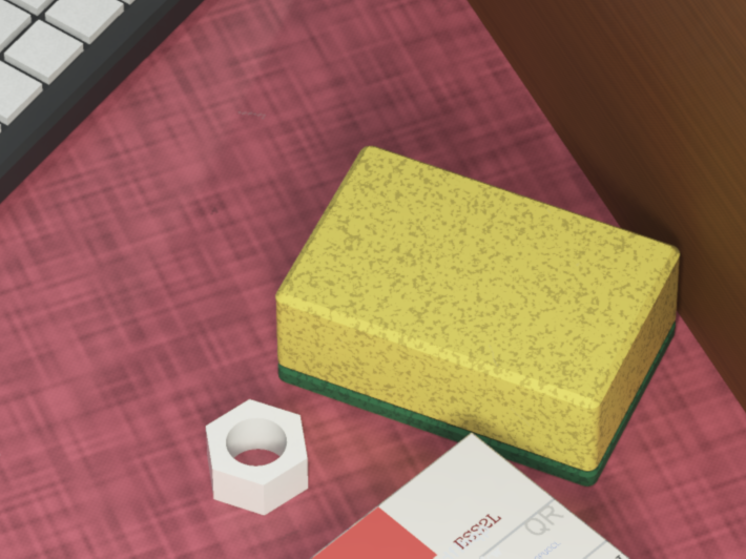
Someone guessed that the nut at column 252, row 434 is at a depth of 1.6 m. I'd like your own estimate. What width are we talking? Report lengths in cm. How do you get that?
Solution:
Distance from the camera ≈ 148.8 cm
Edges: (209, 464), (305, 449)
Apparent span = √((305 − 209)² + (464 − 449)²) = 97 px
Focal length ≈ 5530 px
Real span = distance from the camera × apparent span / focal length = 148.8 × 97 / 5530 = 2.6 cm
